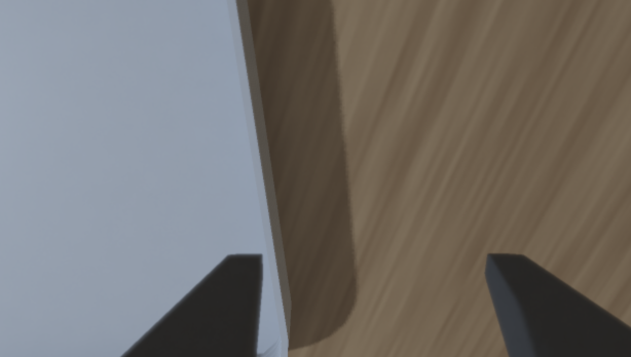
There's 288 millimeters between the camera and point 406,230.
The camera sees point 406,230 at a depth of 288 millimeters.
